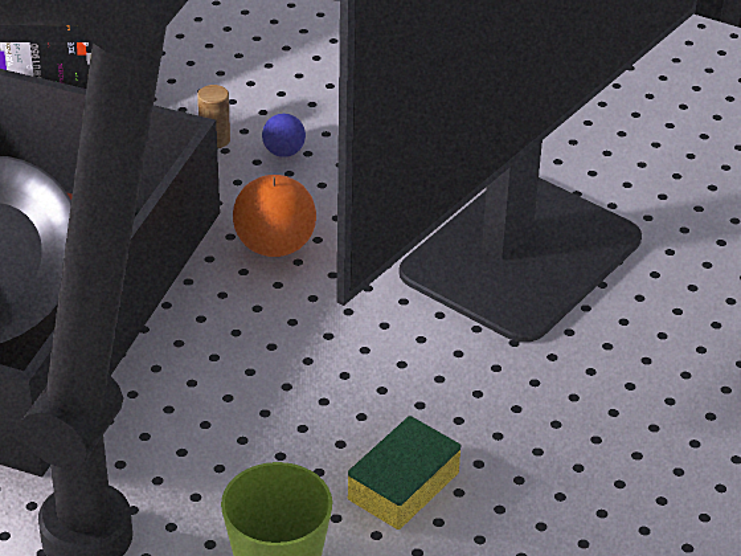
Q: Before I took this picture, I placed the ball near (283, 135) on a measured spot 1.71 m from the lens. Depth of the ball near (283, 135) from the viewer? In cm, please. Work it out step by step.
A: Distance = 171.0 cm (your figure)
There's nothing to calculate: the depth is 171.0 cm.
